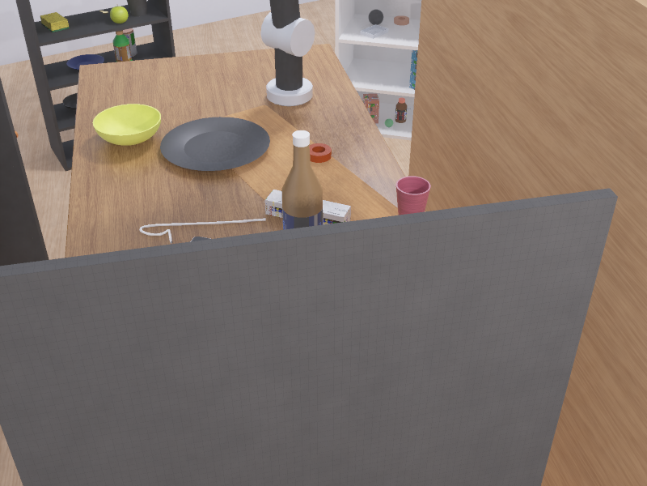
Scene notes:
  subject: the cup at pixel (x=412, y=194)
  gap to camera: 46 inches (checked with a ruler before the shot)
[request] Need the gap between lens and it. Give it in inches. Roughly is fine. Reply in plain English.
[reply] The depth is 46 inches.
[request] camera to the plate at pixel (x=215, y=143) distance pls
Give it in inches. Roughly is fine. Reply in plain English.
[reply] 56 inches.
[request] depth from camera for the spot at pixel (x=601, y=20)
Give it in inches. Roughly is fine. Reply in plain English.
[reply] The depth is 42 inches.
